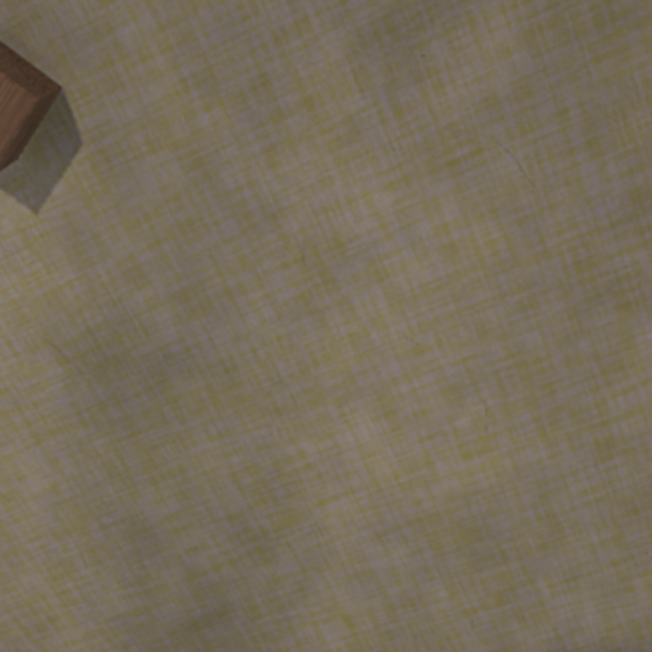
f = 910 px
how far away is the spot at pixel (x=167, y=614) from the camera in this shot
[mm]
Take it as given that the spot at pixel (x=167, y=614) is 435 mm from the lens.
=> 435 mm
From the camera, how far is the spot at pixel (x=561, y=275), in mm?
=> 372 mm
